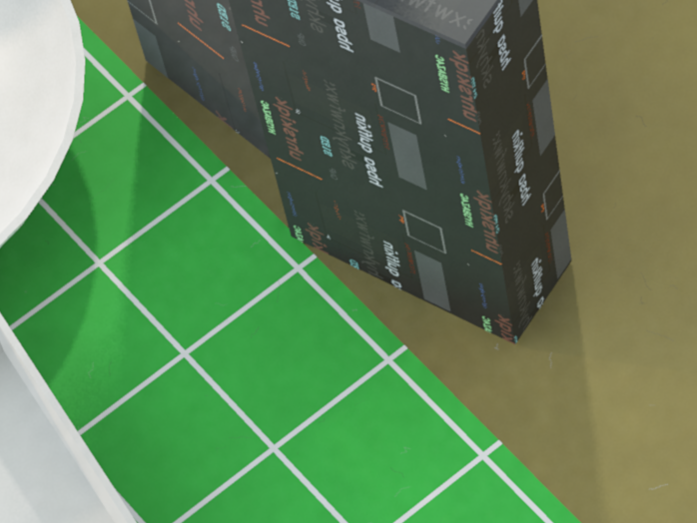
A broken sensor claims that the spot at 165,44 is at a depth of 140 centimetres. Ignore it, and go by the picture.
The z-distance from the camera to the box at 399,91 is 96.5 centimetres.
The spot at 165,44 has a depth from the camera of 111.1 centimetres.
